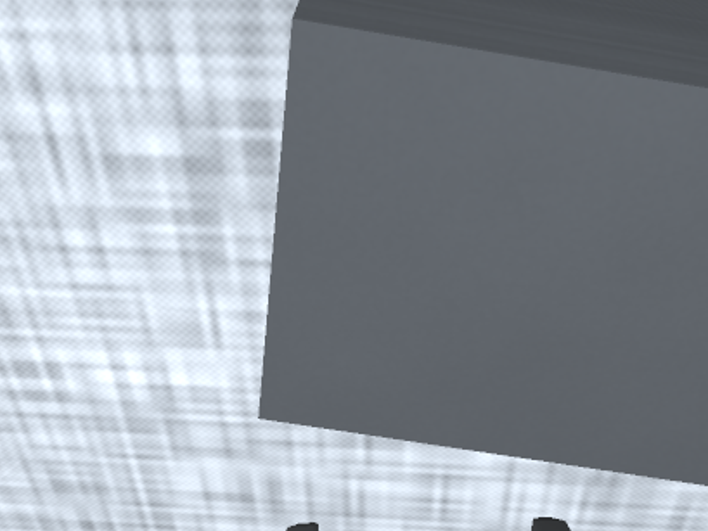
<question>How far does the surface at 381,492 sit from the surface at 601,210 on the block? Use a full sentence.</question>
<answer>A string stretched from the surface at 601,210 on the block to the surface at 381,492 would measure 0.103 meters.</answer>
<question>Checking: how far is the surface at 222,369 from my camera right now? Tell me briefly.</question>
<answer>The surface at 222,369 is at a depth of 0.15 meters.</answer>
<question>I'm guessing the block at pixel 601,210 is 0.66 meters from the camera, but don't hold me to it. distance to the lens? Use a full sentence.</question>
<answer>Measured from the camera, the block at pixel 601,210 is 0.078 meters away.</answer>
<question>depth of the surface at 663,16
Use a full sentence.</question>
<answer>Relative to the camera, the surface at 663,16 sits at a depth of 0.083 meters.</answer>
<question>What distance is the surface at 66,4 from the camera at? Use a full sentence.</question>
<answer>The distance from the camera to the surface at 66,4 is 0.113 meters.</answer>
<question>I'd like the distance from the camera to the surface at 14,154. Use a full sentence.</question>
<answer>The camera is separated from the surface at 14,154 by 0.127 meters.</answer>
